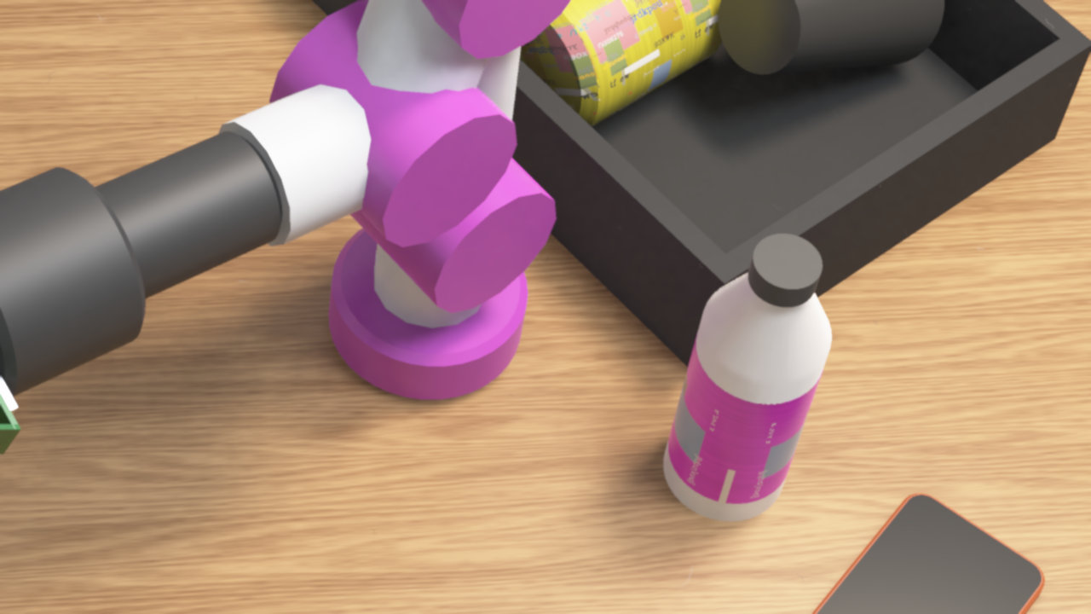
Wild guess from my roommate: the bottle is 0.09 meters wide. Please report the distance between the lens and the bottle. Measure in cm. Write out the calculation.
Actual size ~ 5.7 cm
Endpoints: (691, 356), (813, 397)
Apparent size = sqrt((813 - 691)**2 + (397 - 356)**2) = 129 px
Focal length ~ 2800 px
Distance = focal length * actual size / apparent size = 2800 * 5.7 / 129 = 123.7 cm
